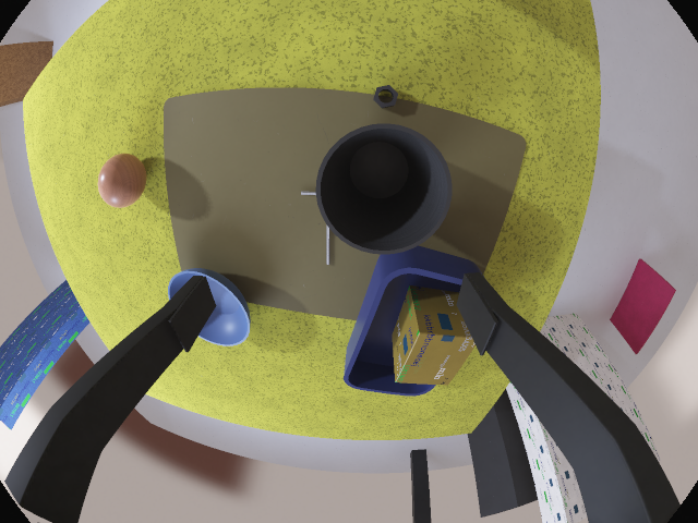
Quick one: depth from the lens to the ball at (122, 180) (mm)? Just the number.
192

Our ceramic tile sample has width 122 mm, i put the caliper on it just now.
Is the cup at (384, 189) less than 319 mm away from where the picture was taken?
Yes.

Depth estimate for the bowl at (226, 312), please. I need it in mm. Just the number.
334

